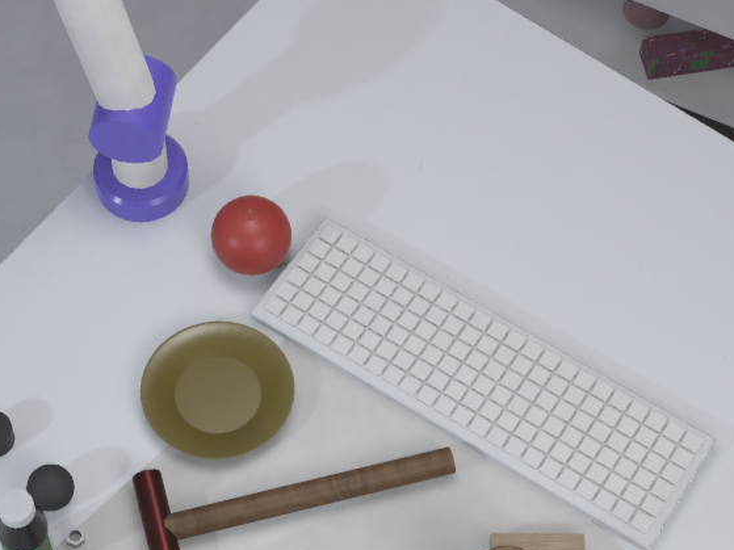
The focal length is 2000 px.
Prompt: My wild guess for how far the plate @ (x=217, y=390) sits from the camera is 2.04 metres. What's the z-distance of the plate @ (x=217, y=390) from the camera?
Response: 1.87 metres, roughly.

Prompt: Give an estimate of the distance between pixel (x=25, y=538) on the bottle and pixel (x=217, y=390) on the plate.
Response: Approximately 0.26 metres.

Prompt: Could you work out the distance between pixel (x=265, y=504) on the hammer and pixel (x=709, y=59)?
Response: About 1.21 metres.

